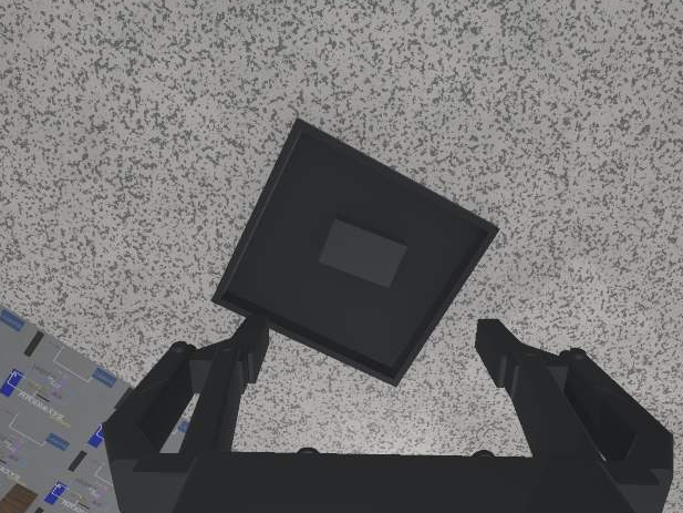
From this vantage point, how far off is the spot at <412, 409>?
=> Around 30 centimetres.
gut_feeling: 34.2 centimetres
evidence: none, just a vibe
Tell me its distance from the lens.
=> Maybe 30 centimetres.
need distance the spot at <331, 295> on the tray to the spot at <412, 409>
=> approx 10.5 centimetres
